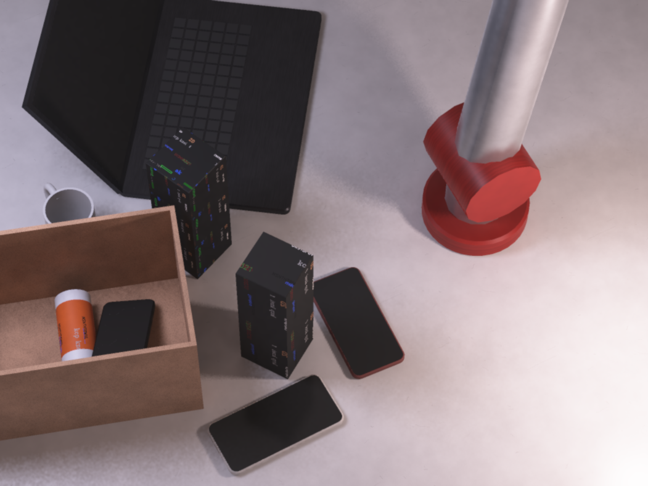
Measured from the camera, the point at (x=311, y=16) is 2.65 m away.
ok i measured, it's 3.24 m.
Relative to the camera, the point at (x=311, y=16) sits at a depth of 3.24 m.
